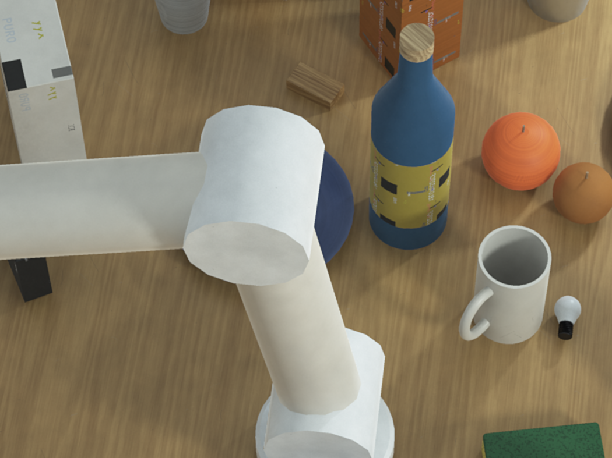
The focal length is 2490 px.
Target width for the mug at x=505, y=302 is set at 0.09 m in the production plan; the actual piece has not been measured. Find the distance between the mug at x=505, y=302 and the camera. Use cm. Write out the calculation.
True size ≈ 6.7 cm
Opposite edges: (475, 278), (545, 296)
Size in pixels = √((545 - 475)² + (296 - 278)²) = 72 px
Depth = focal length × true size / size in pixels = 2490 × 6.7 / 72 = 231.7 cm
